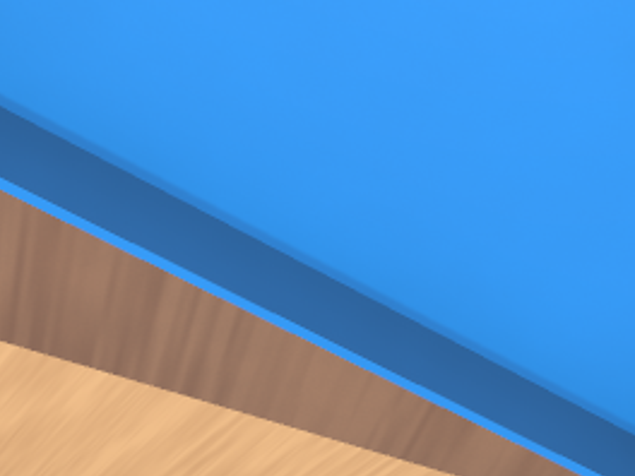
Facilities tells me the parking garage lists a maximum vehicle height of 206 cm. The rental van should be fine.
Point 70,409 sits 31 cm from the camera.
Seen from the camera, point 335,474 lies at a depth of 31 cm.
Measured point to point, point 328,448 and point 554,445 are 7 cm apart.
